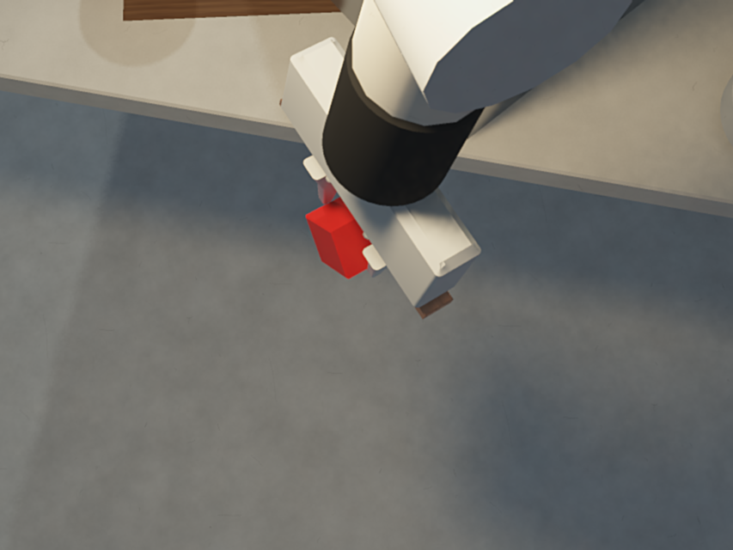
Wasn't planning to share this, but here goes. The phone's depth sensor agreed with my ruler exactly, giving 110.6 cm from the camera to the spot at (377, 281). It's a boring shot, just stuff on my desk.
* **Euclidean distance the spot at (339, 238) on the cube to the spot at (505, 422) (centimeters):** 67.7
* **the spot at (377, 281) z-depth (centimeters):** 110.6
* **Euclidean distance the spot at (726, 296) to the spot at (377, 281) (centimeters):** 35.7
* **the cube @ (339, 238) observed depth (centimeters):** 42.4
